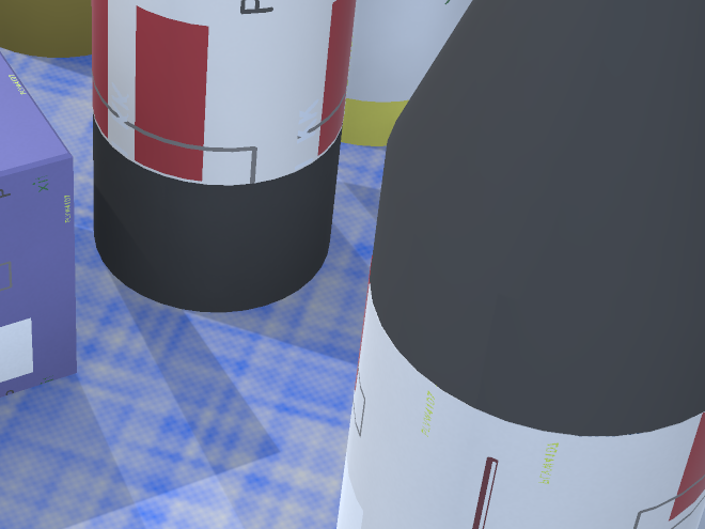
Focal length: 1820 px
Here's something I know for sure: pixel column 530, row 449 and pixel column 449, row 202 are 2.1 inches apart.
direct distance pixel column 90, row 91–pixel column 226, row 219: 5.2 inches.
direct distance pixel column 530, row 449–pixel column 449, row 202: 2.1 inches.
